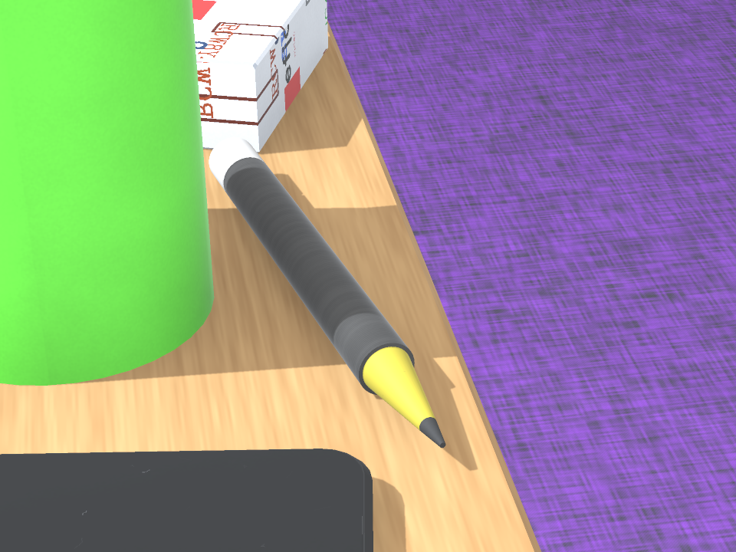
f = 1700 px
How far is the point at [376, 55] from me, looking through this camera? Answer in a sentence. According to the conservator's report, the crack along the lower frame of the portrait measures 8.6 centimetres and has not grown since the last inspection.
The point at [376, 55] sits 254 centimetres from the camera.
